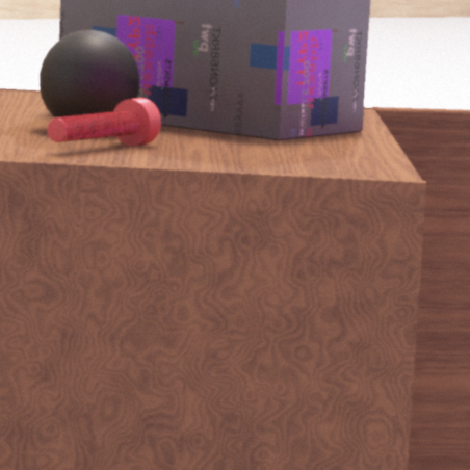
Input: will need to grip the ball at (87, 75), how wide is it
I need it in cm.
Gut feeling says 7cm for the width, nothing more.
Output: 4.1
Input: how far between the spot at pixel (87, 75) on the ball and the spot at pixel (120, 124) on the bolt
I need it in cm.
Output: 4.3
